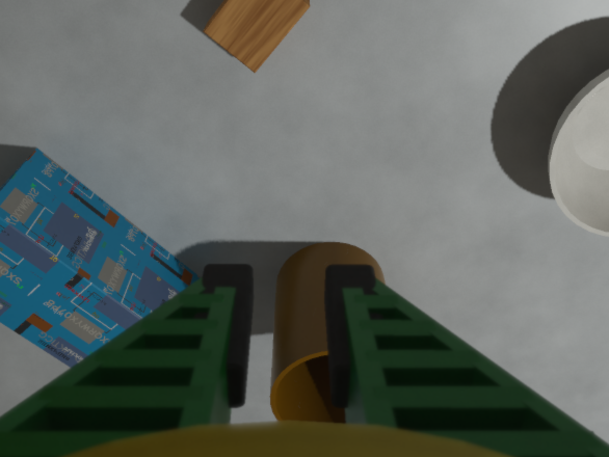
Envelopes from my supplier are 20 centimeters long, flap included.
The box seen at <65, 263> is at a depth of 35.5 centimeters.
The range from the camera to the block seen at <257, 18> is 33.4 centimeters.
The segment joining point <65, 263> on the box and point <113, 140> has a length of 8.8 centimeters.
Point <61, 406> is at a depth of 7.2 centimeters.
